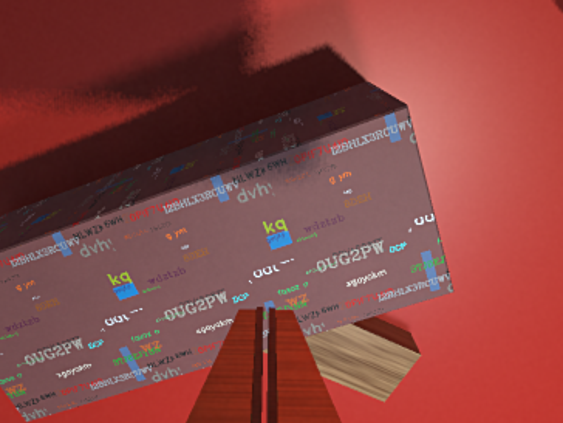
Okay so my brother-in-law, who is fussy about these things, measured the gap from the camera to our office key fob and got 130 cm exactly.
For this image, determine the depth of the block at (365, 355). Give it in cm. I'd estimate 26 cm.
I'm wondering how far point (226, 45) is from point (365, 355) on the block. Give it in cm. I'd say 17.5 cm.
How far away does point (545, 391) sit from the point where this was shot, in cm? Roughly 30 cm from the viewpoint.
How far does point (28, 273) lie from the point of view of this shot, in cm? 18 cm or so.
